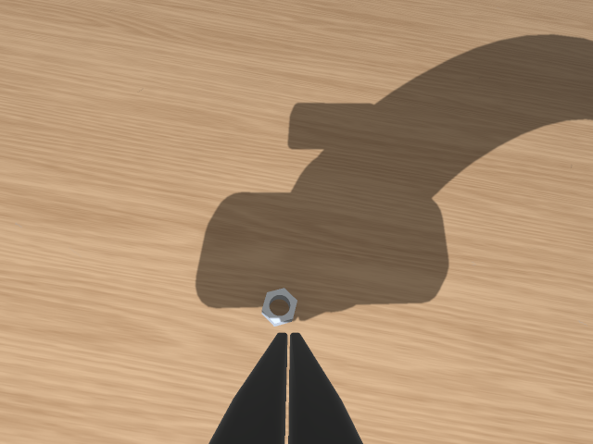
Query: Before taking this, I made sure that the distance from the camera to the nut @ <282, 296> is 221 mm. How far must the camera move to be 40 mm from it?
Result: 181 mm
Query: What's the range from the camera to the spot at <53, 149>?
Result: about 270 mm
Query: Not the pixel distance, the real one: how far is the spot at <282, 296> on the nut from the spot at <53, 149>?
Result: about 229 mm
